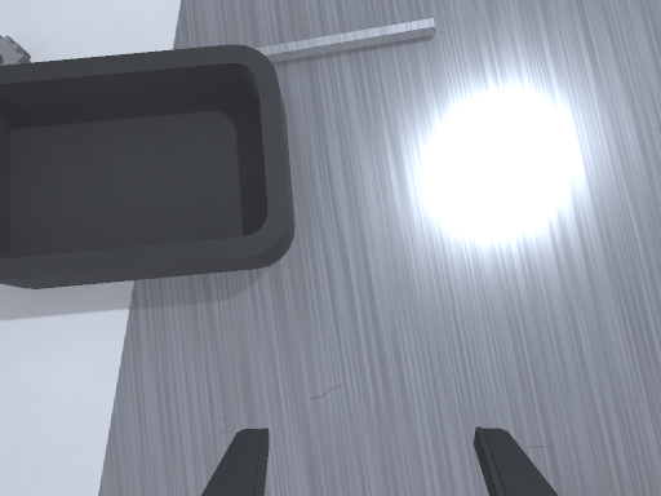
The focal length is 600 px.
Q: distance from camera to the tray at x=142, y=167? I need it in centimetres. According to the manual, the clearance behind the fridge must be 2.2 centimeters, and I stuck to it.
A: roughly 24 centimeters
